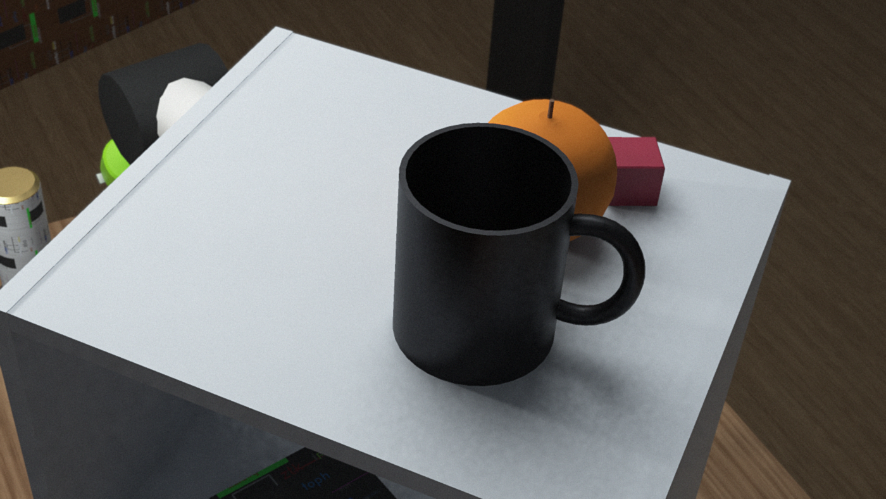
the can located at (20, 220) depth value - 1.197 m
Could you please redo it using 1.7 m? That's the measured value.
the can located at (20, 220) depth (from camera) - 1.7 m
